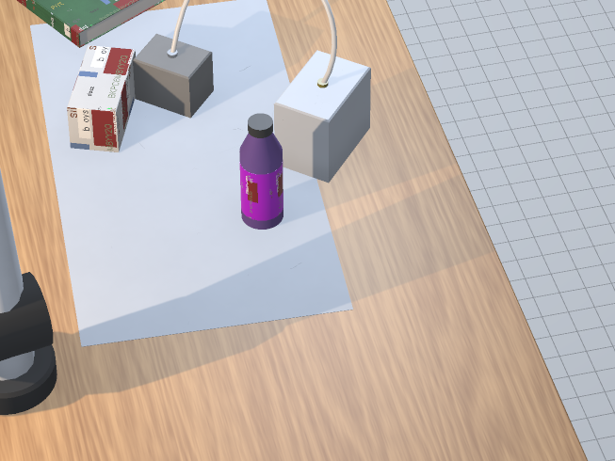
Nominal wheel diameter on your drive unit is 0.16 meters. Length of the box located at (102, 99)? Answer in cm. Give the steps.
Depth ≈ 311.9 cm
Opposite edges: (96, 150), (106, 47)
Size in the image = √((106 - 96)² + (150 - 47)²) = 103 px
Focal length ≈ 2470 px
Real size = depth · size in the image / focal length = 311.9 · 103 / 2470 = 13.0 cm
